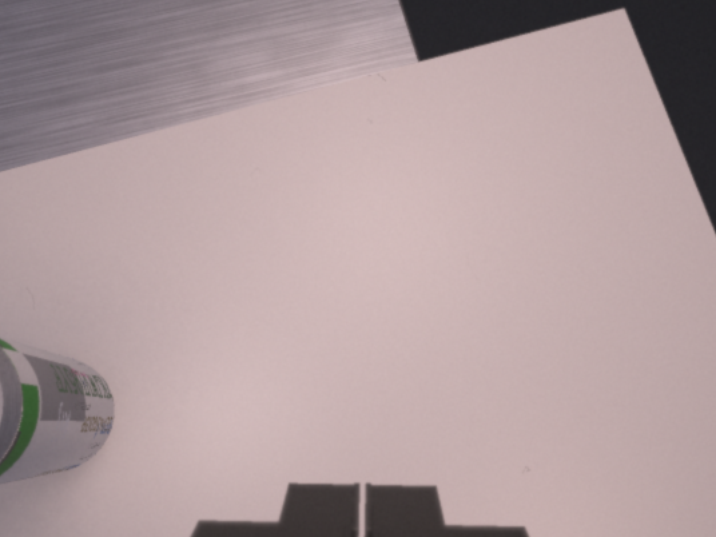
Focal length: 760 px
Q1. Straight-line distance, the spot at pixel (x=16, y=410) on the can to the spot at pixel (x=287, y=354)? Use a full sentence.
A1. Going straight from the spot at pixel (x=16, y=410) on the can to the spot at pixel (x=287, y=354) covers 6.2 in.

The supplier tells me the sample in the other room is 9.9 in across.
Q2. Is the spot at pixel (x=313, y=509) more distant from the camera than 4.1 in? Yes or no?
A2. yes

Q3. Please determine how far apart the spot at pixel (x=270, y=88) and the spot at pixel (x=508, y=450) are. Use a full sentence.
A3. Going straight from the spot at pixel (x=270, y=88) to the spot at pixel (x=508, y=450) covers 8.8 in.

